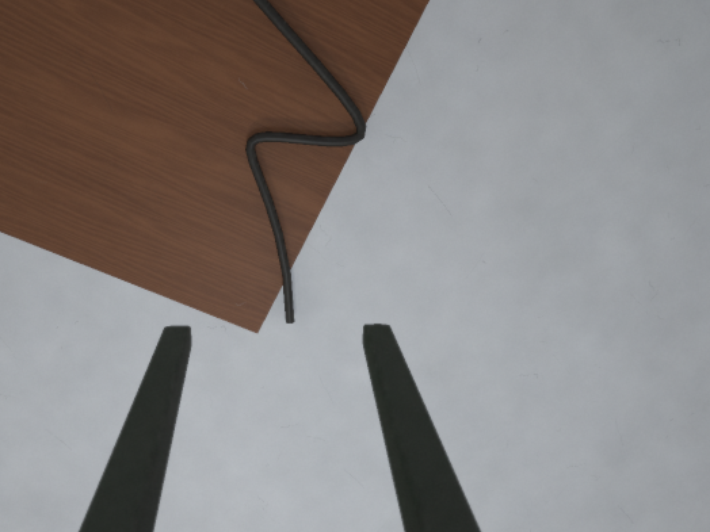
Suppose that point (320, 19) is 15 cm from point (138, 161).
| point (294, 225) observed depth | 43 cm. |
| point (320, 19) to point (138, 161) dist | 15 cm. |
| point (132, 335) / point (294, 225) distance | 15 cm. |
